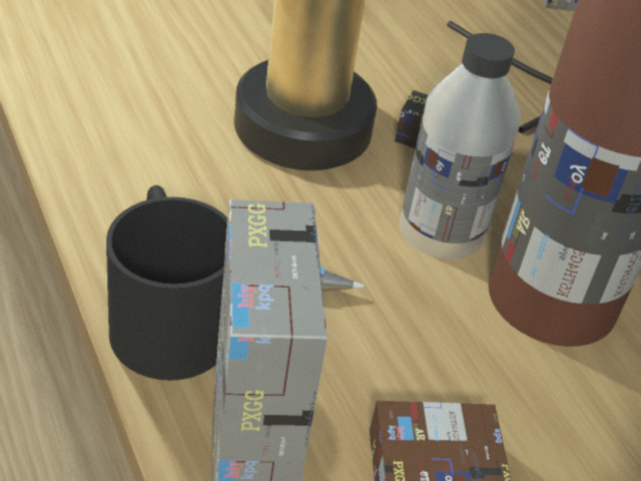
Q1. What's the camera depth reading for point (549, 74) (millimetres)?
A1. 908 mm

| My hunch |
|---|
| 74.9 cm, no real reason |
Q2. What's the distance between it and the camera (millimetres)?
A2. 908 mm

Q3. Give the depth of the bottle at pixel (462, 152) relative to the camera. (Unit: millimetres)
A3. 662 mm

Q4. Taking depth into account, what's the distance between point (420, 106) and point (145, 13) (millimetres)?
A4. 265 mm

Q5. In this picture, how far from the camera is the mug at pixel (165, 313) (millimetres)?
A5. 581 mm

